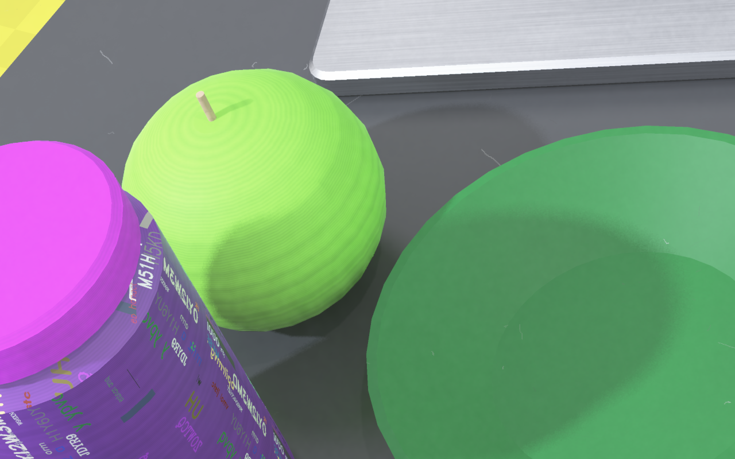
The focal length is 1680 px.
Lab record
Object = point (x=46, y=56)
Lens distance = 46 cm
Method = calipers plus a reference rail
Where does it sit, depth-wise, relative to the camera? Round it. 46 cm.
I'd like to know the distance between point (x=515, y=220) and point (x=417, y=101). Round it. About 6 cm.
